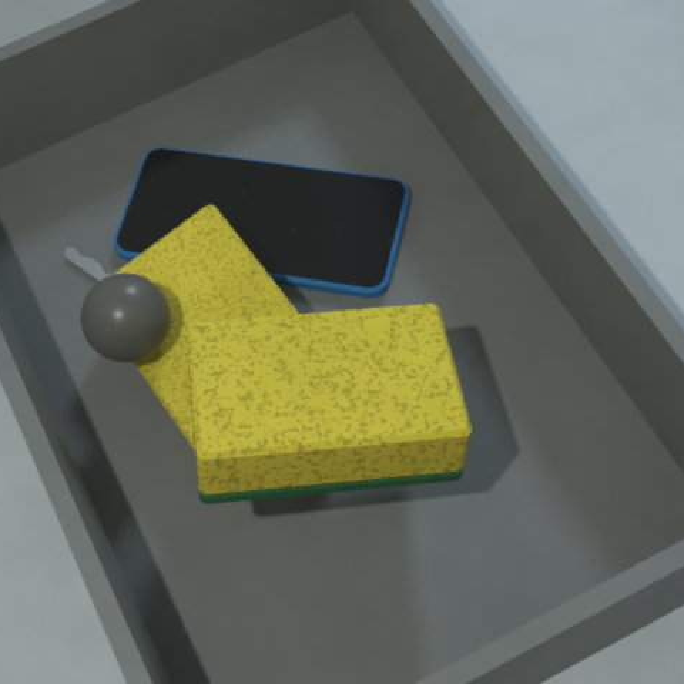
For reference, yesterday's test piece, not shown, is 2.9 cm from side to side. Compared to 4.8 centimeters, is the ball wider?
No.
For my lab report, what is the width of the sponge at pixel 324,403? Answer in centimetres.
7.5 centimeters.
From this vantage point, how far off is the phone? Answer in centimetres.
62.4 centimeters.
